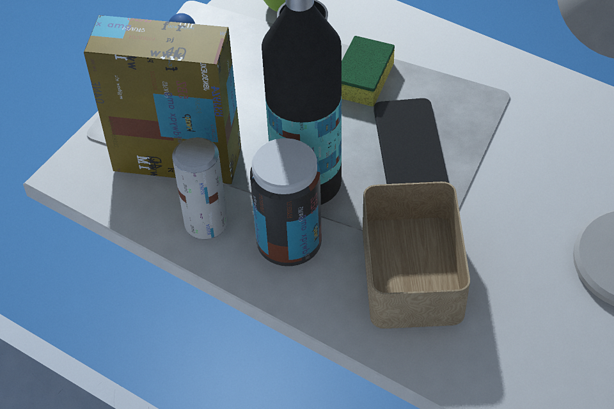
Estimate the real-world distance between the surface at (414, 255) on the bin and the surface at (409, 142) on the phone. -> 0.6 ft
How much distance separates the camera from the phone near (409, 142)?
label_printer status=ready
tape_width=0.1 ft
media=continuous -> 4.7 ft
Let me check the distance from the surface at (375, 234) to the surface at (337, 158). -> 0.3 ft
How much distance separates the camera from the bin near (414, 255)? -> 4.4 ft
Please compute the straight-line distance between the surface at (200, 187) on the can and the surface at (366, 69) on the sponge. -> 1.1 ft
